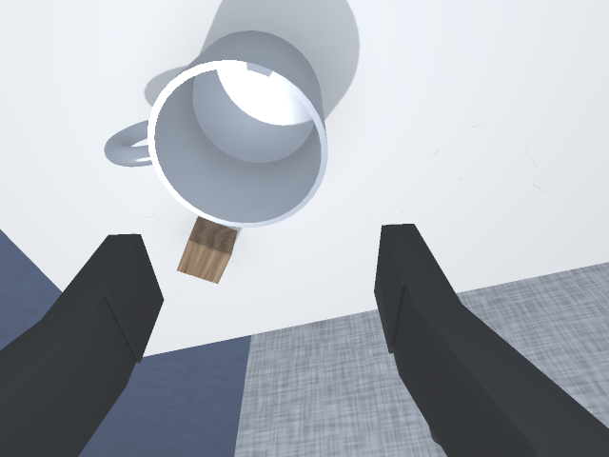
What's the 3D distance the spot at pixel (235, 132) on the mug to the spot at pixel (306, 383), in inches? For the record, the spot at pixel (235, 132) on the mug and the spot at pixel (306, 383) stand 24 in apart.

24 in

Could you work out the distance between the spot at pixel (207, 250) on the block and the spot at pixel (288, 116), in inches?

about 5 in

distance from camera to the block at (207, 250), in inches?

about 12.1 in

